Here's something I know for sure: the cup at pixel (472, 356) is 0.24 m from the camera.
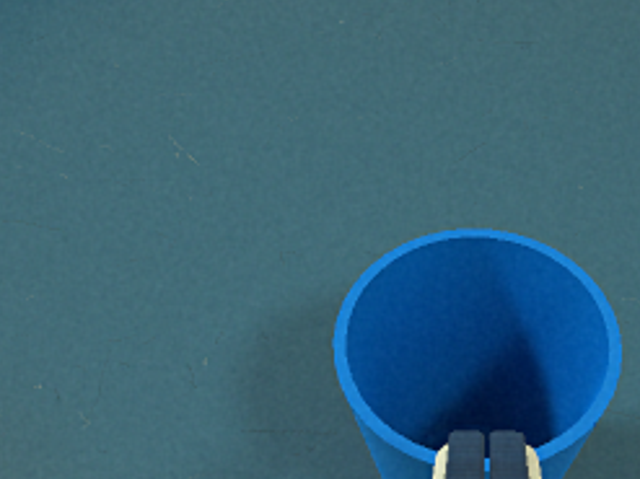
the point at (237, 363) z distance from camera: 0.301 m
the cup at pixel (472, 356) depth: 0.24 m
